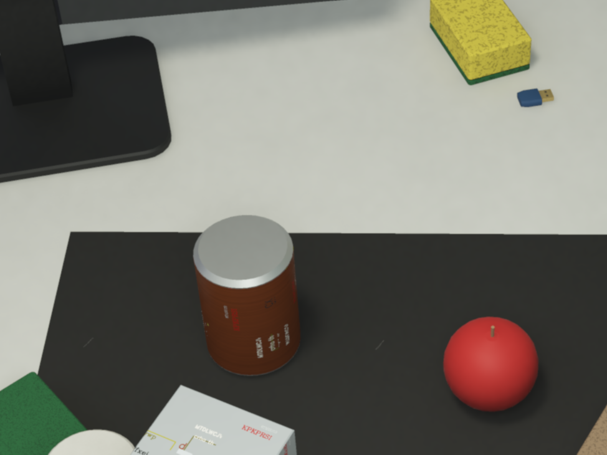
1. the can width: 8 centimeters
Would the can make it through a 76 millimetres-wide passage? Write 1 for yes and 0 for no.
0
